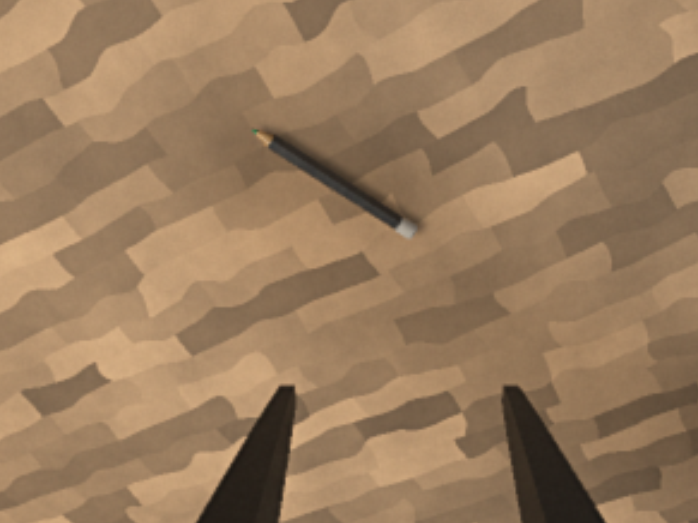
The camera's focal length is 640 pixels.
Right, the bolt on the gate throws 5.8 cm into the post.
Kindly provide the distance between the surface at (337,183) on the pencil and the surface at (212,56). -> The distance from the surface at (337,183) on the pencil to the surface at (212,56) is 8.8 cm.
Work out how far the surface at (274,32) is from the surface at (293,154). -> The straight-line distance between the surface at (274,32) and the surface at (293,154) is 6 cm.
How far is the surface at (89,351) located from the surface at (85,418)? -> As the crow flies, the surface at (89,351) to the surface at (85,418) is 5.7 cm.
